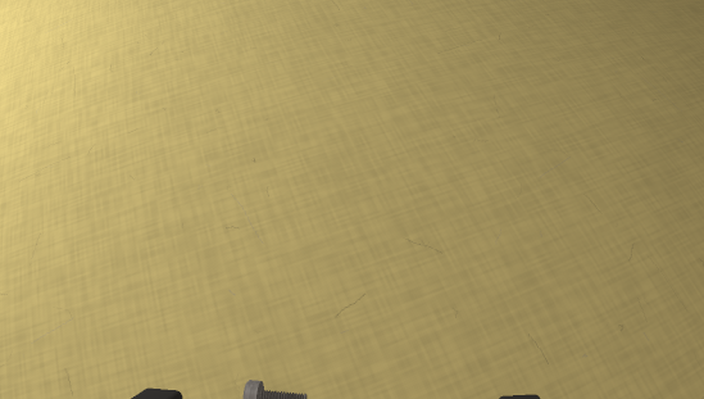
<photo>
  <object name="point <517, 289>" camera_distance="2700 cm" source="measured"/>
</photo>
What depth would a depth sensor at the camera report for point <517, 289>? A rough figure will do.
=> That 2700 cm doesn't fit this picture. I'd estimate 26 cm.
